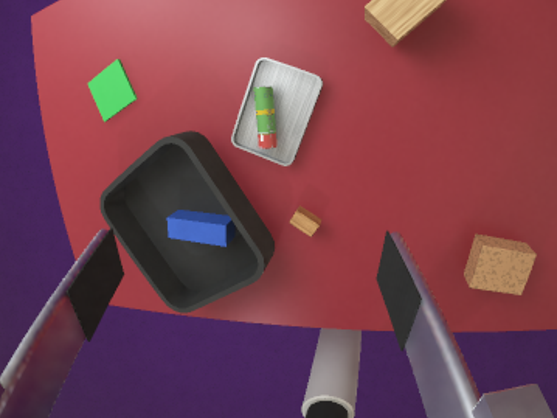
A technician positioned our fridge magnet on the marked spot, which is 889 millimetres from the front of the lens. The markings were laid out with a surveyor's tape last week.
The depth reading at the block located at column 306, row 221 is 414 millimetres.
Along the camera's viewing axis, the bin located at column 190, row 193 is 458 millimetres out.
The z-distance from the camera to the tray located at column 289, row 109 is 394 millimetres.
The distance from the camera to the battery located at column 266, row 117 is 383 millimetres.
